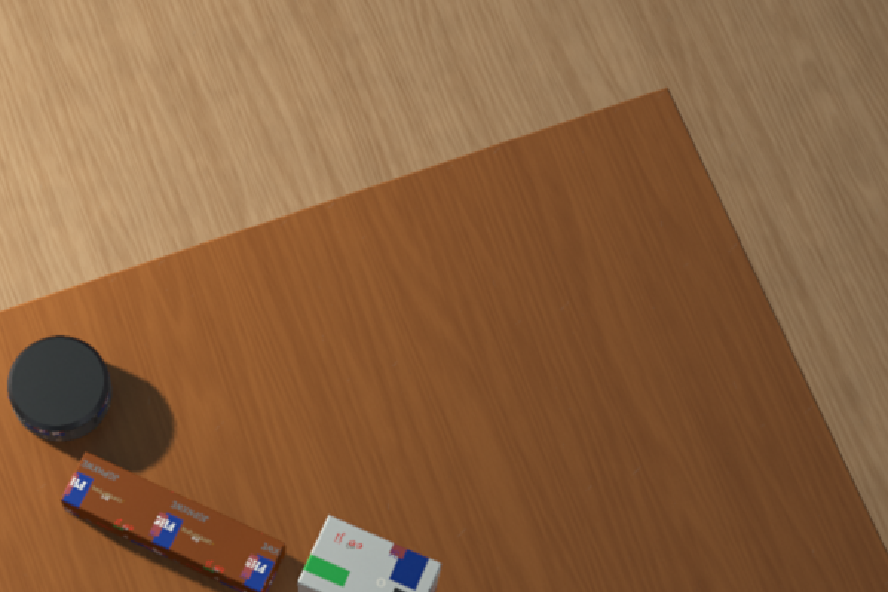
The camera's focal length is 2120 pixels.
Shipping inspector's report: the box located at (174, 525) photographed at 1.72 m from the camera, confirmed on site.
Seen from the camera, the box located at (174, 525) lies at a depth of 1.72 m.
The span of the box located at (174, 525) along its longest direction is 0.18 m.
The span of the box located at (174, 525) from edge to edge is 0.05 m.
